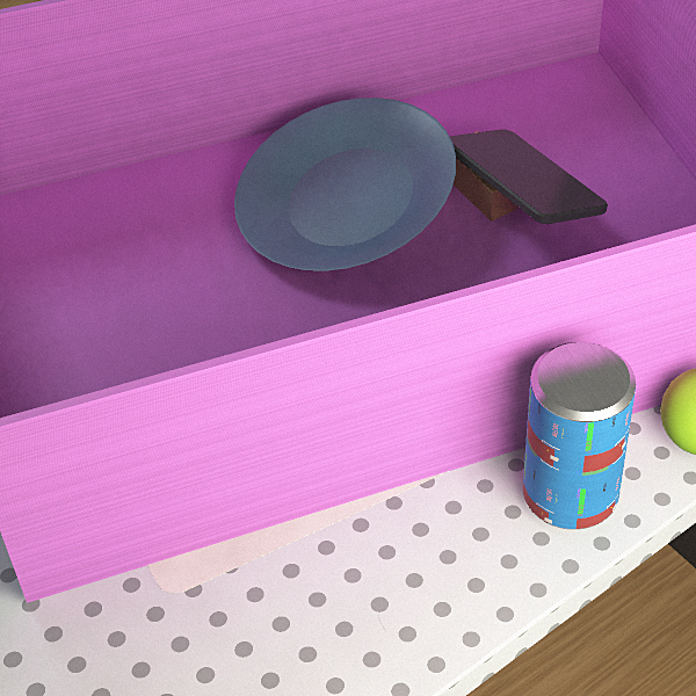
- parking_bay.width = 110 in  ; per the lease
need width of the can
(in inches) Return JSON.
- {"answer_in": 2.5}
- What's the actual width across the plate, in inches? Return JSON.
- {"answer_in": 7.1}
